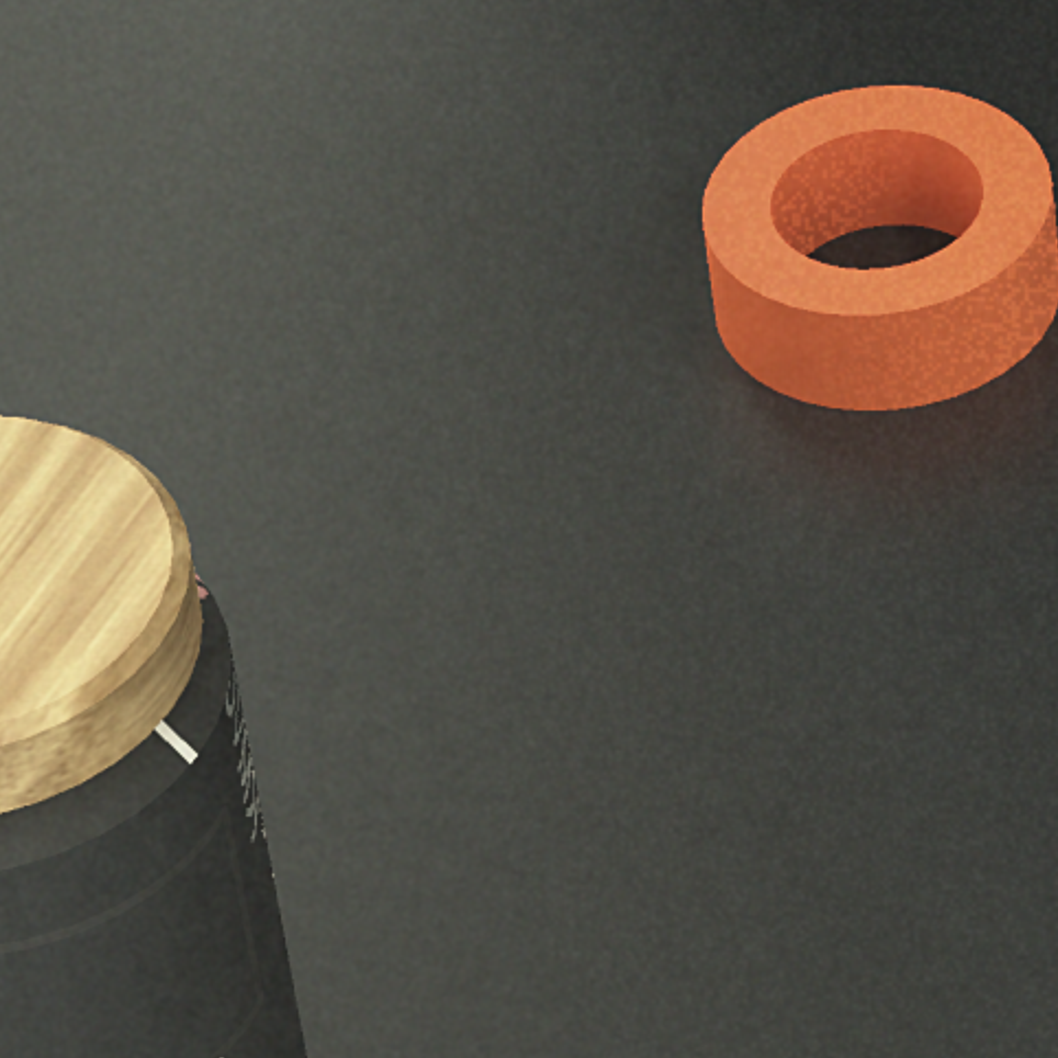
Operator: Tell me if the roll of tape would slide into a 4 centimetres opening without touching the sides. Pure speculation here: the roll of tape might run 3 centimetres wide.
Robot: Nope.
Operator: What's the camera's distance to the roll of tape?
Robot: 135.5 centimetres.
